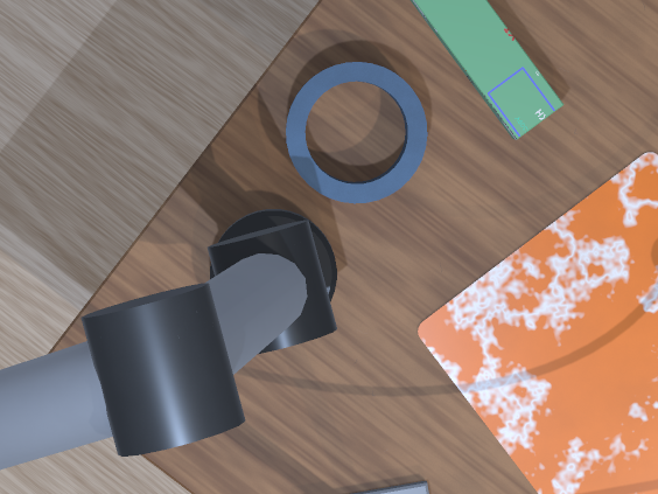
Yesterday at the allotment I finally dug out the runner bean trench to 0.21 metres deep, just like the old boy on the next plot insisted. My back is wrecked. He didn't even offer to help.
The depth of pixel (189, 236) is 2.14 metres.
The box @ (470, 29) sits 2.1 metres from the camera.
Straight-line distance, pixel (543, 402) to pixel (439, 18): 0.3 metres.
